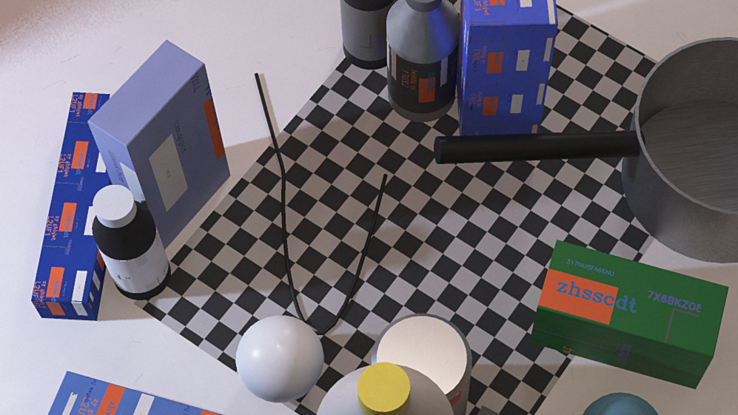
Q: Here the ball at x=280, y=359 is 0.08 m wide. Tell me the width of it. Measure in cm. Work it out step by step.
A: True size = 8.0 cm (your figure)
Answer: 8.0 cm
